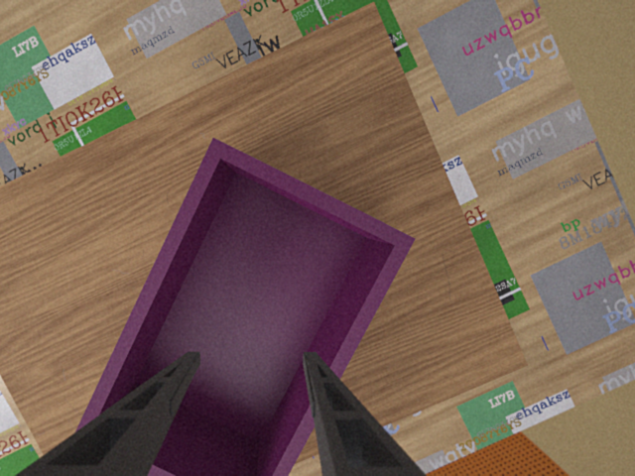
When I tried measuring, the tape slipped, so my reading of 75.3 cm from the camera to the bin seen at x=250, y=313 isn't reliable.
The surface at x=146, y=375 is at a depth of 19.4 cm.
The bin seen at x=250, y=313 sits 20 cm from the camera.
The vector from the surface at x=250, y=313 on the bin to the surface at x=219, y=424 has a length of 8 cm.
